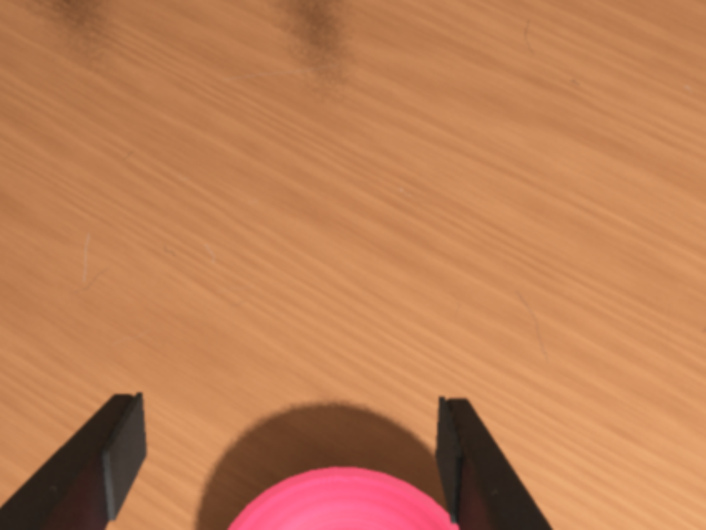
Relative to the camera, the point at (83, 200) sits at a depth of 12.2 inches.
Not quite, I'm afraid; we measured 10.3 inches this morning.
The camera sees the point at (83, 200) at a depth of 10.3 inches.
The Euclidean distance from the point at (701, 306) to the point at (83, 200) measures 8.1 inches.
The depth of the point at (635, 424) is 8.9 inches.
